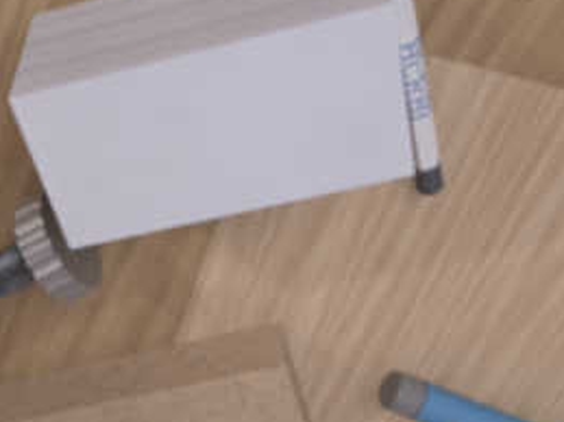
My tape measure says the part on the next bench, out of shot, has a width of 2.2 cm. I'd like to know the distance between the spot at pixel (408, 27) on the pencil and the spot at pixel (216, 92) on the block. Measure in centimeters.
About 7.5 centimeters.
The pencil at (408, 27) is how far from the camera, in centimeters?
About 29.1 centimeters.
